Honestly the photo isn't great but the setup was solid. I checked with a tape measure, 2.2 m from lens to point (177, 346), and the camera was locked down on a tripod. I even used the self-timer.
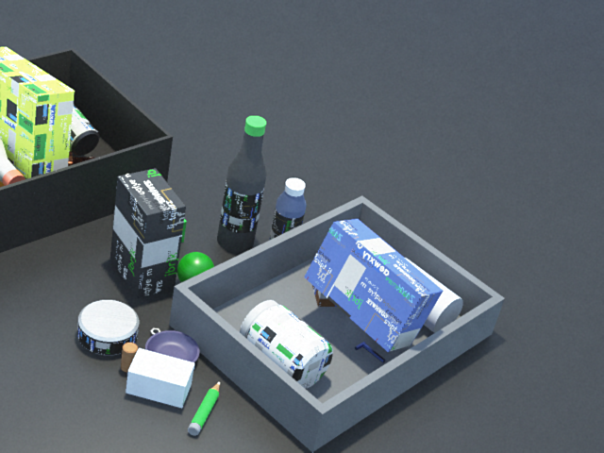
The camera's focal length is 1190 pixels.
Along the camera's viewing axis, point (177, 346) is 2.2 m out.
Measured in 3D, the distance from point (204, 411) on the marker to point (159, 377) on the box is 0.1 m.
